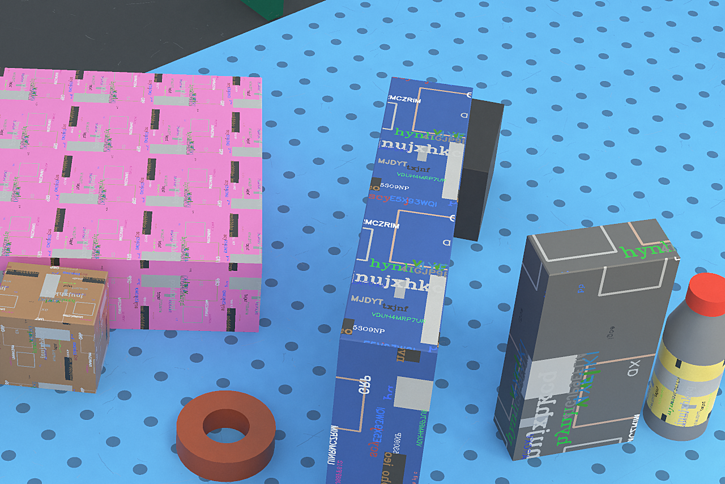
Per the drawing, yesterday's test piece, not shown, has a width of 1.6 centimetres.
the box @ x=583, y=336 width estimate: 10 centimetres
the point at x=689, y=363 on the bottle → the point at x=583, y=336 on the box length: 9.1 centimetres
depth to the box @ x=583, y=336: 113.6 centimetres
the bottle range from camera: 118 centimetres
